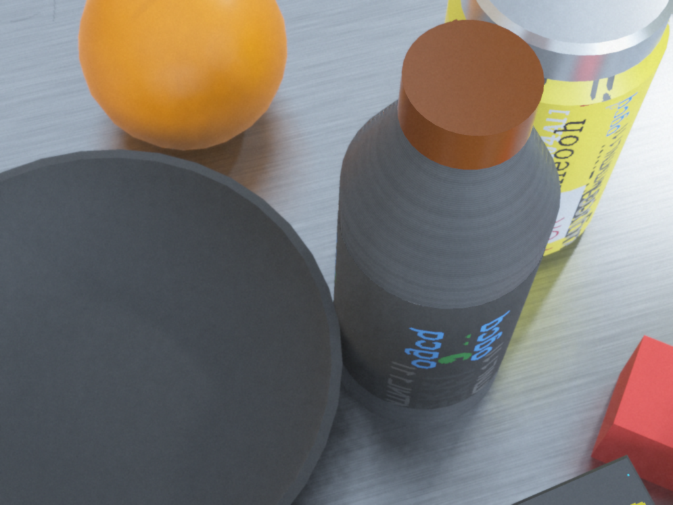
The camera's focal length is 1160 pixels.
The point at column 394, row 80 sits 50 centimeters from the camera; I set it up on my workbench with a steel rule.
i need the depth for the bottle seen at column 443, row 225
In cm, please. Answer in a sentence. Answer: That's 31.1 centimeters.
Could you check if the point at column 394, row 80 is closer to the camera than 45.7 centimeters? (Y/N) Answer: N.
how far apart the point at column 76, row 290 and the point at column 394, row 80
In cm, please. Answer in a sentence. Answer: It comes to 16.3 centimeters.
